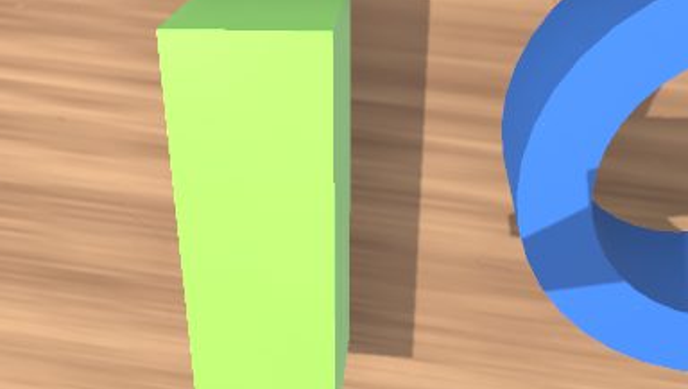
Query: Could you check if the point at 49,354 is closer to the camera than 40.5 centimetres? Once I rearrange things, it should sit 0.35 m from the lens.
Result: Yes
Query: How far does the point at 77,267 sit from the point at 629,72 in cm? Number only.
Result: 20.3
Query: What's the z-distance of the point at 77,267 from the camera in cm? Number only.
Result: 29.4
